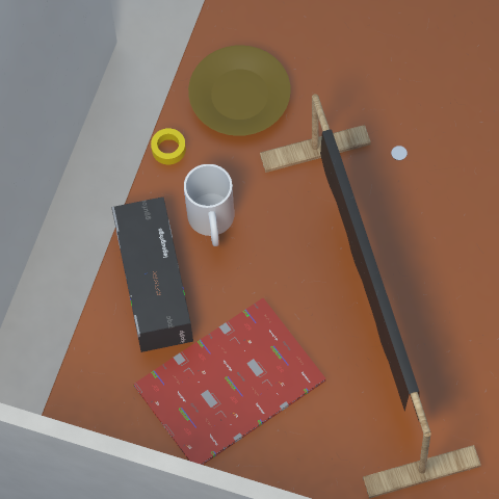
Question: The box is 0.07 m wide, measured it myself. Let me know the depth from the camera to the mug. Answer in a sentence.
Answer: In camera coordinates, the mug has a depth of 3.11 m.

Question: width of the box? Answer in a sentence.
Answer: The box measures 0.07 m across.

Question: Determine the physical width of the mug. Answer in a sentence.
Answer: For the mug, the width is 0.06 m.

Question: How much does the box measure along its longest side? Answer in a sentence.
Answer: Along its longest axis, the box measures 0.2 m.

